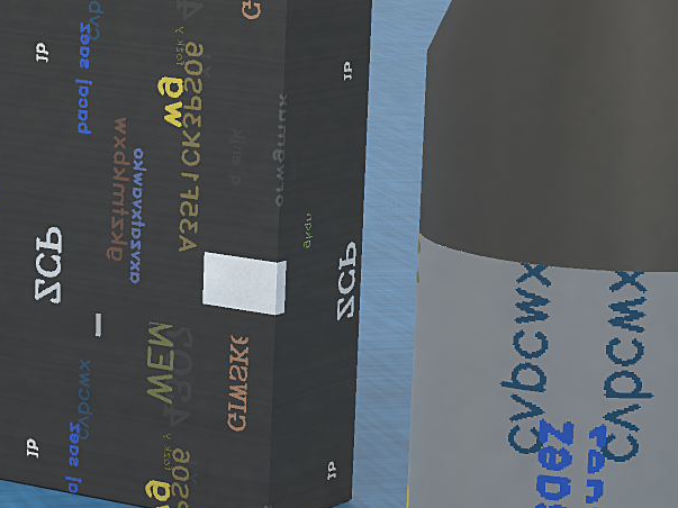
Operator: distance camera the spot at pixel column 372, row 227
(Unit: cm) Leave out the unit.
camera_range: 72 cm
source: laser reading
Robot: 72
